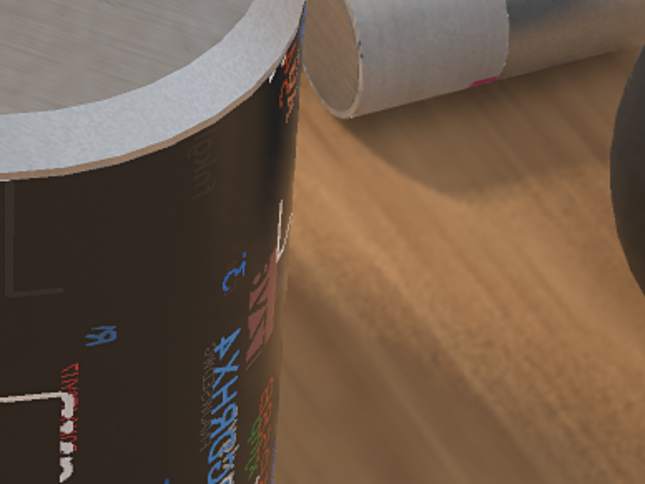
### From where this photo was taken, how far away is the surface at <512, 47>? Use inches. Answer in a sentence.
It's roughly 21.3 inches from the lens.

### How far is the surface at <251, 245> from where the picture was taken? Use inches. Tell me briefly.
Looks like 15.1 inches.

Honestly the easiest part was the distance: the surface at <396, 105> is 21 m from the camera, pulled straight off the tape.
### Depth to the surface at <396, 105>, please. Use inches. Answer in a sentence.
It looks closer to 21.4 inches, so I'd double-check that 21 m.

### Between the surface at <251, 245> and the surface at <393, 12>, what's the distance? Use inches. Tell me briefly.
About 6 inches, straight-line.

